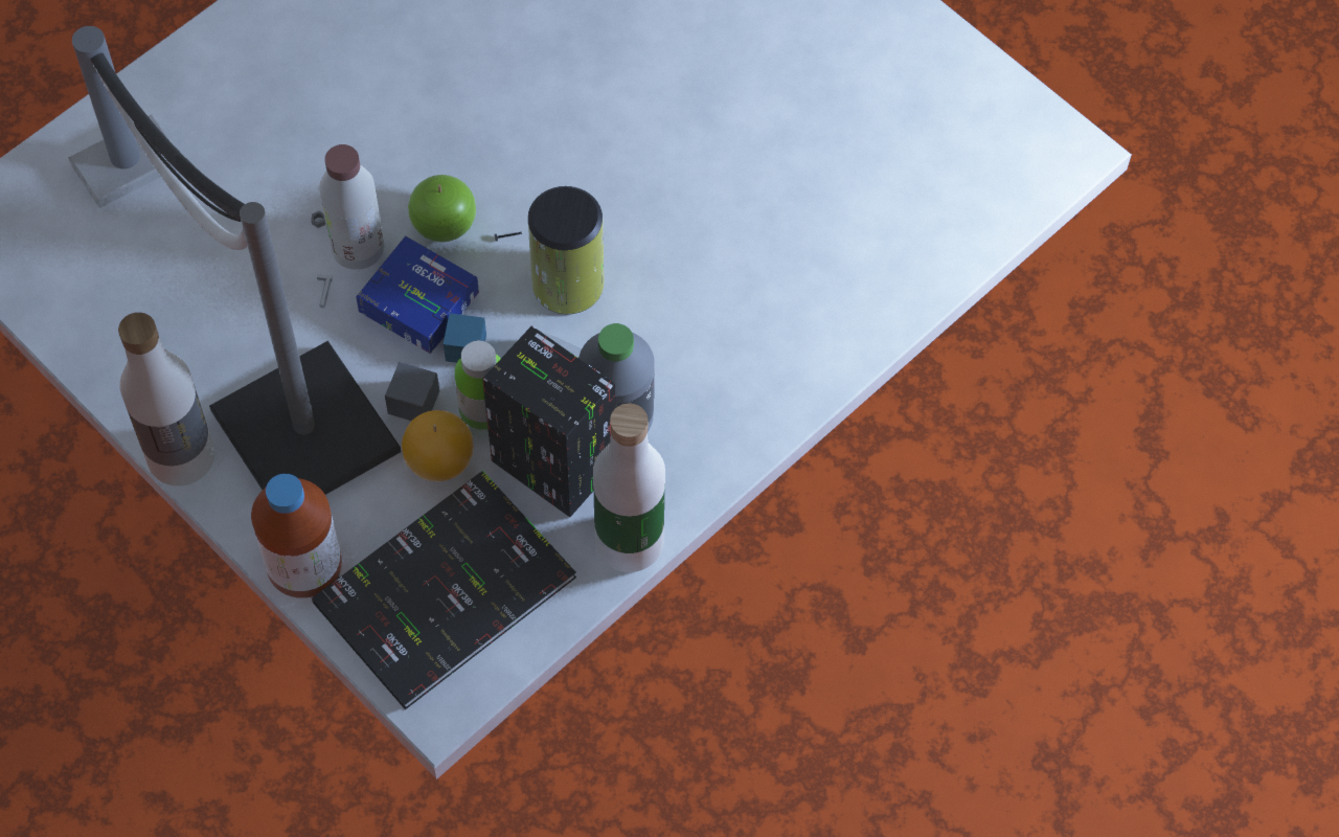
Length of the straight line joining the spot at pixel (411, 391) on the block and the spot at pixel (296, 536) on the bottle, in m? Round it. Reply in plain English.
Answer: Around 0.2 metres.
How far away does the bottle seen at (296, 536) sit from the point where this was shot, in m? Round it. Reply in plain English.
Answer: Approximately 2.2 metres.
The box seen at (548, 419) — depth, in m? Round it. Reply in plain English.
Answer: I'd estimate 2.2 metres.
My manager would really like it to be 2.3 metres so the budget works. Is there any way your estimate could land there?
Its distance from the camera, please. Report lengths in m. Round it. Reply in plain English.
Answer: I'd estimate 2.2 metres.
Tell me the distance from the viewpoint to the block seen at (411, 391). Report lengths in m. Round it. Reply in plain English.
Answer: 2.3 metres, roughly.
